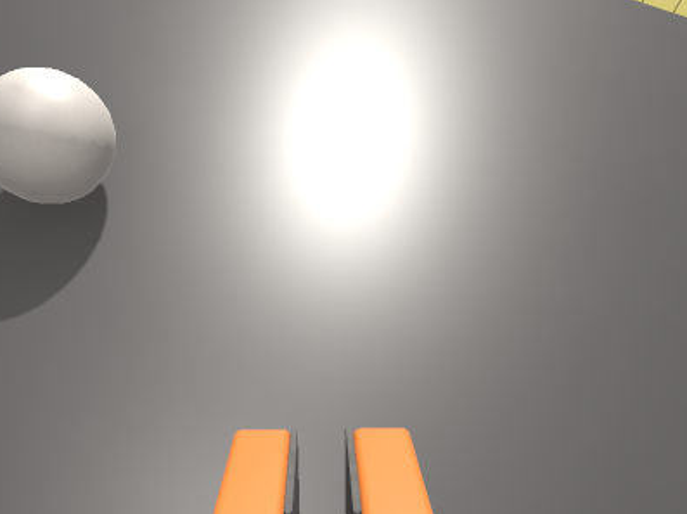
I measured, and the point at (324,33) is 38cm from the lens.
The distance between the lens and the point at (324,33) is 38cm.
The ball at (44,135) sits 24cm from the camera.
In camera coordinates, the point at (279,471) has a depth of 12cm.
